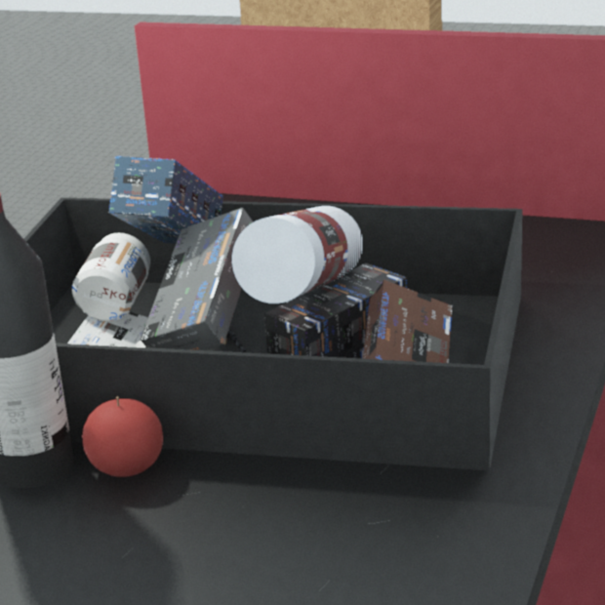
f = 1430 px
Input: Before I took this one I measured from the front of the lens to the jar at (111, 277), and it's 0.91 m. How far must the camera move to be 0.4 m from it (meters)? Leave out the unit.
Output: 0.51
